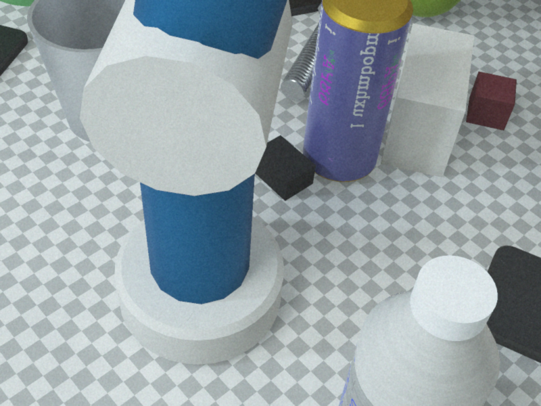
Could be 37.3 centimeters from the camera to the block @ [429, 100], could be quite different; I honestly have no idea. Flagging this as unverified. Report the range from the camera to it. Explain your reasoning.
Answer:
Actual size ~ 4.6 cm
Endpoints: (395, 93), (465, 108)
Apparent size = sqrt((465 - 395)**2 + (108 - 93)**2) = 72 px
Focal length ~ 740 px
Depth = focal length * actual size / apparent size = 740 * 4.6 / 72 = 47.3 cm
